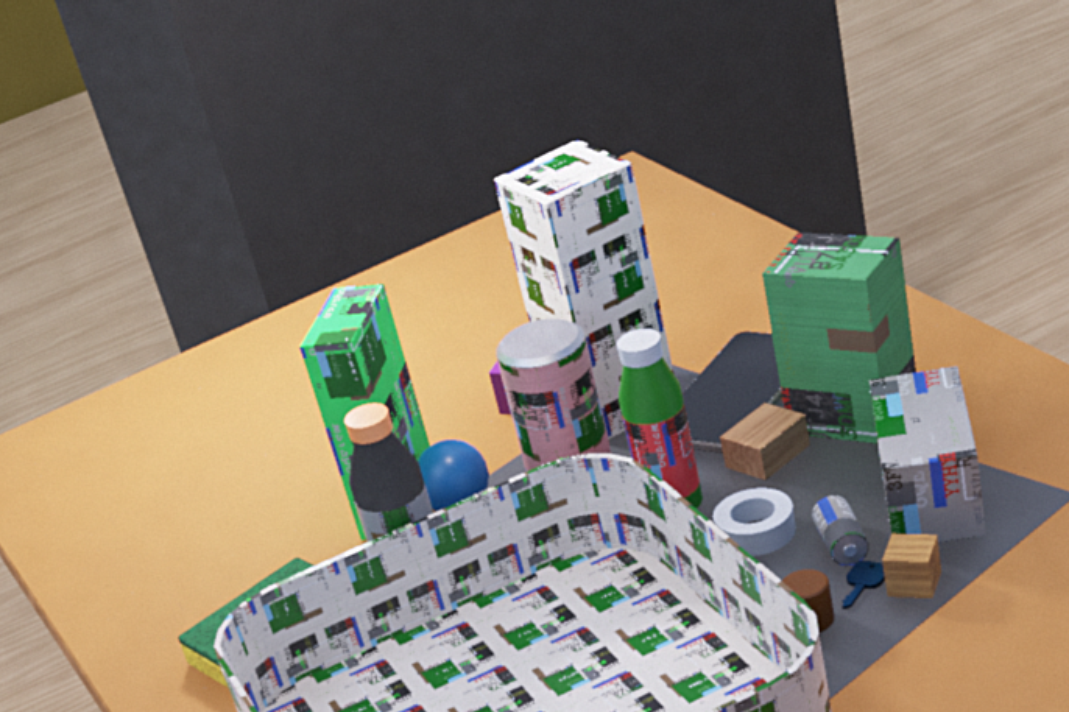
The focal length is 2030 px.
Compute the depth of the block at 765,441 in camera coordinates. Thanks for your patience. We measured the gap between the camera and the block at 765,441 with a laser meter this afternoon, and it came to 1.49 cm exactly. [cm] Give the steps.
1.49 cm can't be right, so I'll go by the picture.
Actual size ≈ 4.6 cm
Edges: (746, 416), (784, 464)
Apparent size = √((784 - 746)² + (464 - 416)²) = 61 px
Depth = focal length × actual size / apparent size = 2030 × 4.6 / 61 = 153.1 cm
